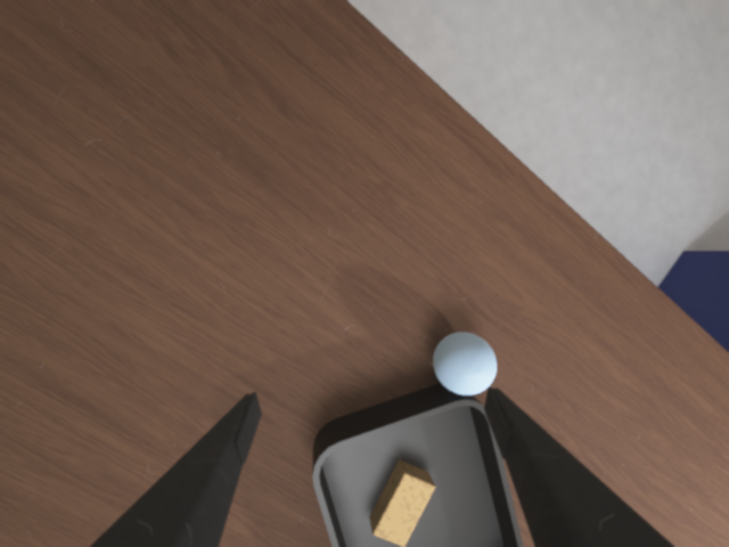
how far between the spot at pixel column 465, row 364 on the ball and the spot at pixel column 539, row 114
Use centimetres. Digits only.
133.9
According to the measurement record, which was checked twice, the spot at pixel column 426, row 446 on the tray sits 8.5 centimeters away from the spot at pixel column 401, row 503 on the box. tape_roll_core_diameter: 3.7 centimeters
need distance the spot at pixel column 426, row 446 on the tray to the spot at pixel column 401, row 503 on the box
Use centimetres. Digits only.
8.5
